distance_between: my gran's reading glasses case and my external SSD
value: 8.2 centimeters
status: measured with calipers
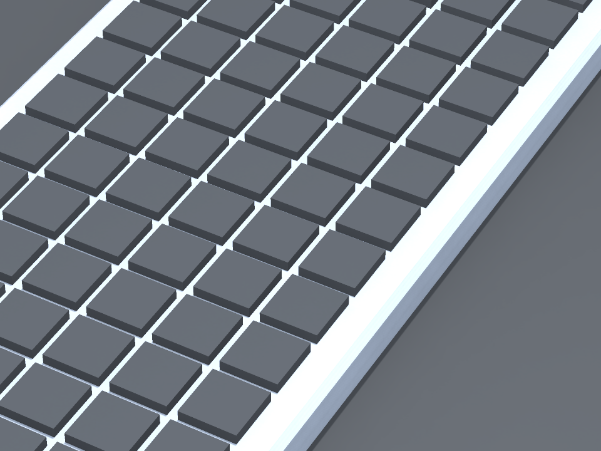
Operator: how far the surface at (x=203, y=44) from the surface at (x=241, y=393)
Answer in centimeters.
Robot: About 13.4 centimeters
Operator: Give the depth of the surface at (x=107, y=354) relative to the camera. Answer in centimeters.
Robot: About 59.7 centimeters
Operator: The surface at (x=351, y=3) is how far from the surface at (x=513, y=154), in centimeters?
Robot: About 7.4 centimeters
